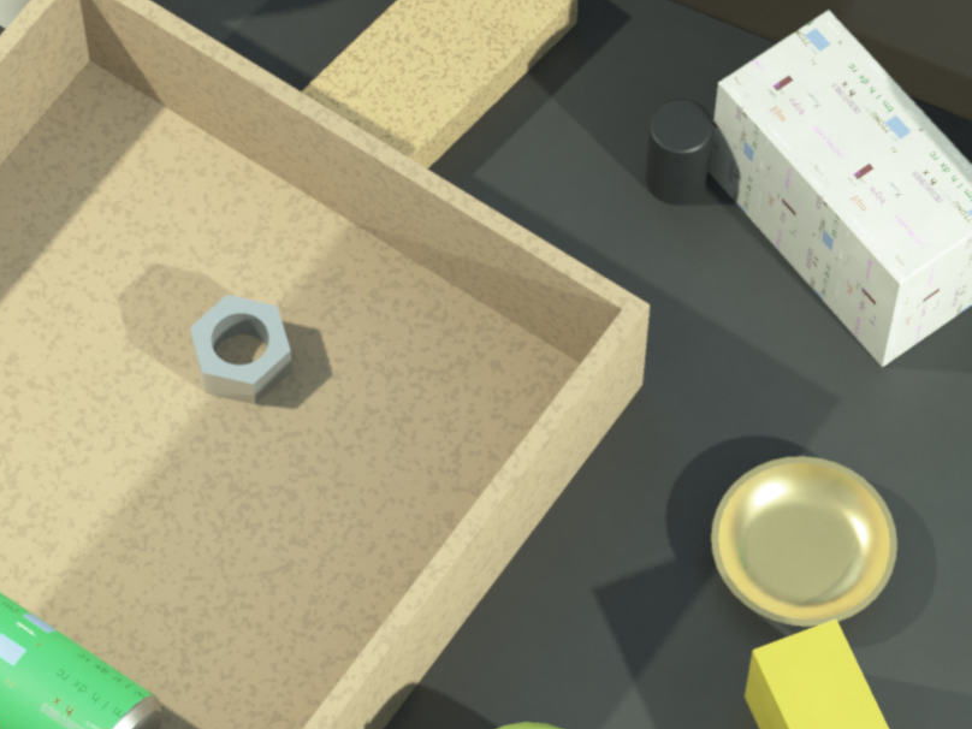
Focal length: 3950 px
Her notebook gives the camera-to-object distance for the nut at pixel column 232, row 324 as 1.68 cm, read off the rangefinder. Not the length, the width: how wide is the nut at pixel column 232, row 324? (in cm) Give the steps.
1.68 cm can't be right, so I'll go by the picture.
Distance from the camera ≈ 168.2 cm
Opposite edges: (197, 361), (285, 336)
Size in pixels = √((285 − 197)² + (361 − 336)²) = 91 px
True size = distance from the camera × size in pixels / focal length = 168.2 × 91 / 3950 = 3.9 cm
